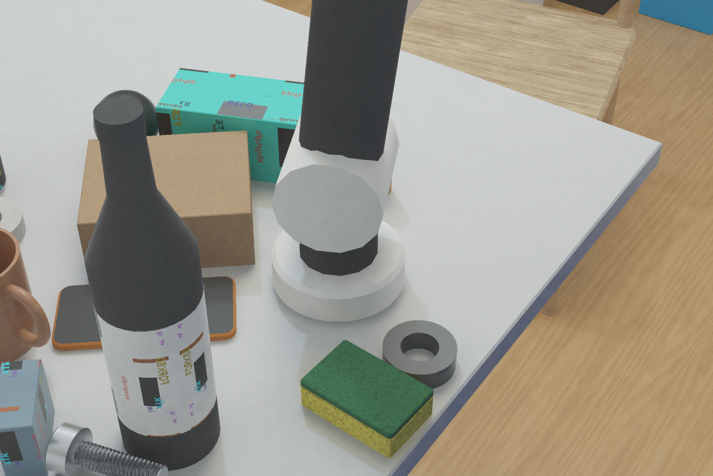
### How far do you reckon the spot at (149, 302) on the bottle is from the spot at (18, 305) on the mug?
0.224m

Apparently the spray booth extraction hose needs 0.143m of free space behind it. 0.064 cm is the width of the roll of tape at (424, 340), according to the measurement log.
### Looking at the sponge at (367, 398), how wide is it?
0.064m

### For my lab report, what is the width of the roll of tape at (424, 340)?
I think there's been a mix-up: it looks like 0.064m, not 0.064 cm.

